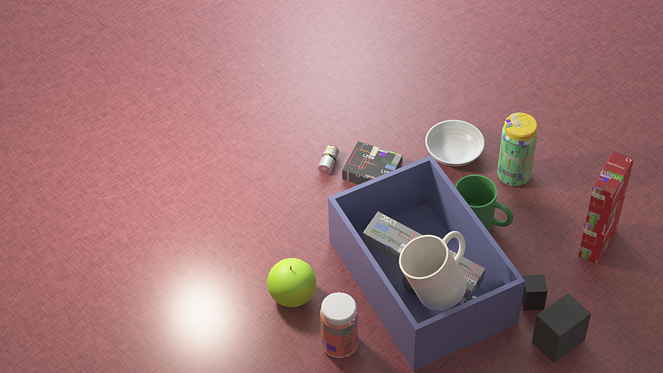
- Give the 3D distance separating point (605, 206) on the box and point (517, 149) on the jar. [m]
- 0.21 m
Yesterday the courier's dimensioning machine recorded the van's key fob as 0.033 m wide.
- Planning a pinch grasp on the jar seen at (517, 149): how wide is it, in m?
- 0.06 m
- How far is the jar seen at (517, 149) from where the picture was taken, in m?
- 2.29 m
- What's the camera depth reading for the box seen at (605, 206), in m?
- 2.15 m
